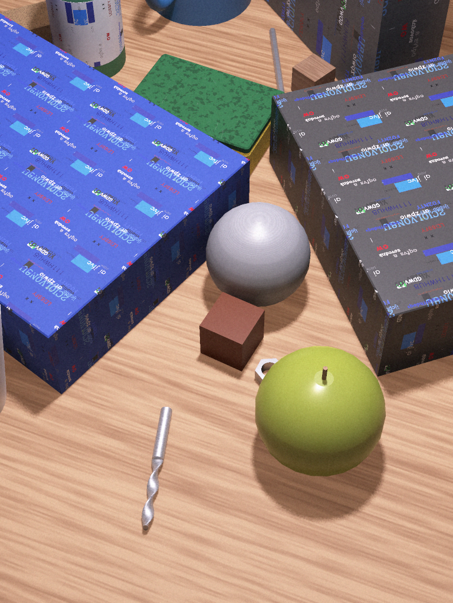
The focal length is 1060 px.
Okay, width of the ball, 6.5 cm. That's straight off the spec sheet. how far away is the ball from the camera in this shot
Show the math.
Actual size = 6.5 cm, as given
Edges: (210, 232), (306, 272)
Apparent size = √((306 − 210)² + (272 − 232)²) = 104 px
Distance from the camera = focal length × actual size ÷ apparent size = 1060 × 6.5 ÷ 104 = 66.2 cm
